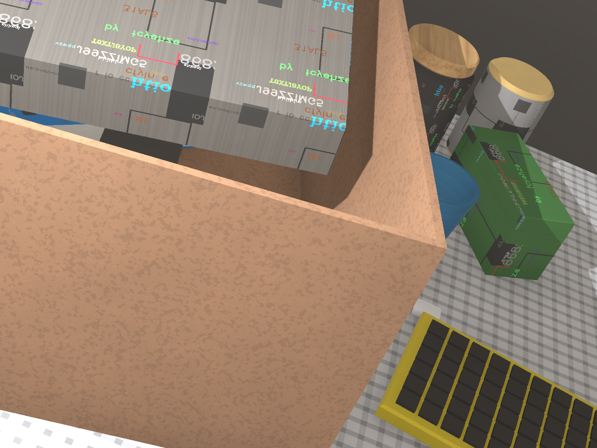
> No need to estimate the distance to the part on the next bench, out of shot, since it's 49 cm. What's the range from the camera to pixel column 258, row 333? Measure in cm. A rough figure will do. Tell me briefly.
Measured from the camera, pixel column 258, row 333 is 64 cm away.
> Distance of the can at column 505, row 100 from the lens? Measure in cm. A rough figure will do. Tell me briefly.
The can at column 505, row 100 is at a depth of 106 cm.
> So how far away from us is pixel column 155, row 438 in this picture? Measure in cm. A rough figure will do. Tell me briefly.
Pixel column 155, row 438 is at a depth of 70 cm.
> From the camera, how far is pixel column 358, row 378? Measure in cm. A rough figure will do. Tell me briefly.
Along the camera's viewing axis, pixel column 358, row 378 is 66 cm out.
